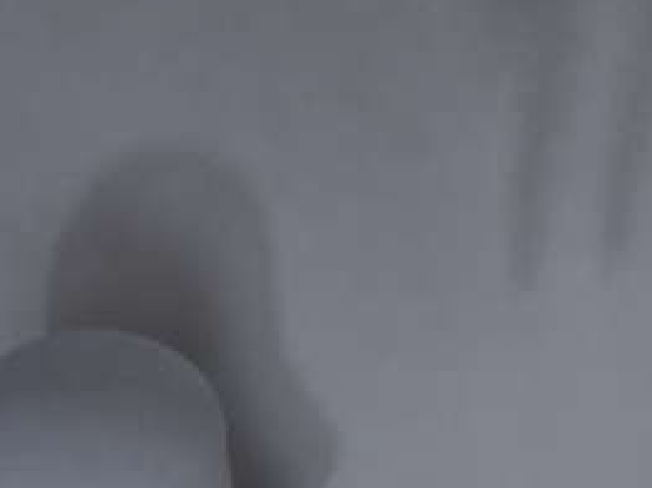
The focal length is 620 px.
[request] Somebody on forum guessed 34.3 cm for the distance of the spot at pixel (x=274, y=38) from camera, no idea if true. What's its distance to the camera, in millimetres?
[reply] 168 mm
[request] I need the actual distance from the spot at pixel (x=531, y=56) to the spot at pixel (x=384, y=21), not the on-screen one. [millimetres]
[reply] 38 mm
